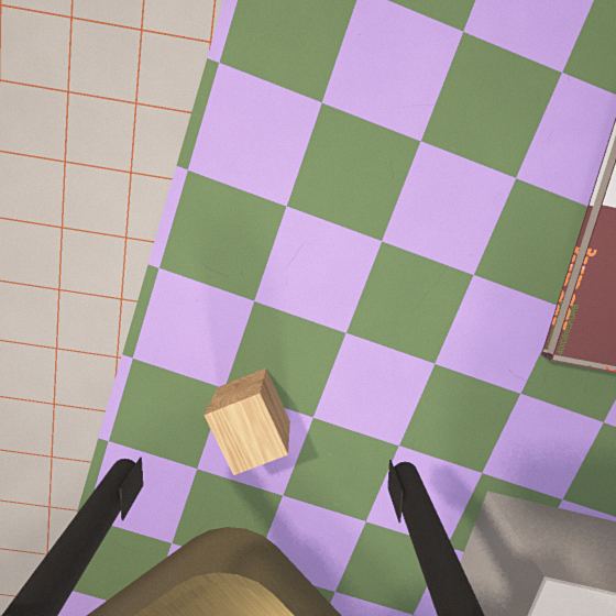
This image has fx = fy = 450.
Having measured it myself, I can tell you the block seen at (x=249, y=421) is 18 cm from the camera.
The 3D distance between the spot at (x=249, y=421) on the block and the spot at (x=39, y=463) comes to 11.6 cm.
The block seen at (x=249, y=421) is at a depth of 18 cm.
